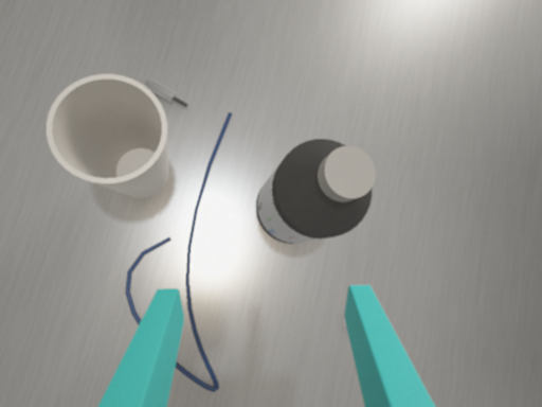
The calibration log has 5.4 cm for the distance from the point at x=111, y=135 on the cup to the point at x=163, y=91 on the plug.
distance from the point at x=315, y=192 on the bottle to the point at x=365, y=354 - 10.5 cm.
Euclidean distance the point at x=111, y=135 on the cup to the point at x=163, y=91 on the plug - 5.4 cm.
